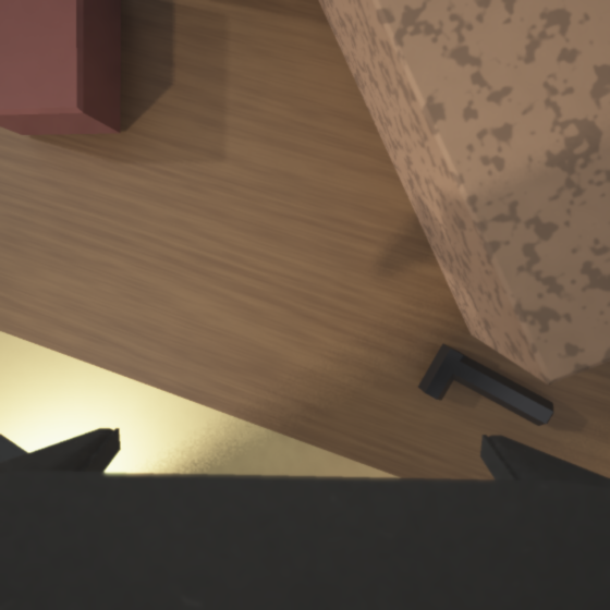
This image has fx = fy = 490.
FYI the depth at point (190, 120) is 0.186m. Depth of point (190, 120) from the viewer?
0.186m
